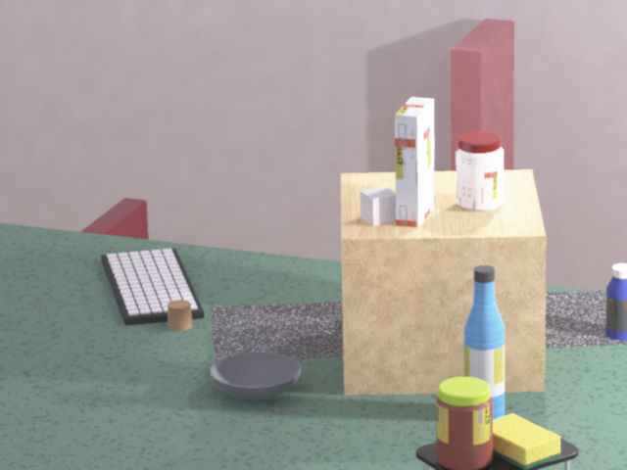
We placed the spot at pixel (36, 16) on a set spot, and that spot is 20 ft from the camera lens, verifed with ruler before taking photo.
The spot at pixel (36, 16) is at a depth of 20 ft.
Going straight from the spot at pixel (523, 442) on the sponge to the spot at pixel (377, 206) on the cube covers 1.5 ft.
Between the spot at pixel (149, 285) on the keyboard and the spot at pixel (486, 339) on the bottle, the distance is 2.1 ft.
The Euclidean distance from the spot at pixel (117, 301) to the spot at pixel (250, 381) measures 1.1 ft.
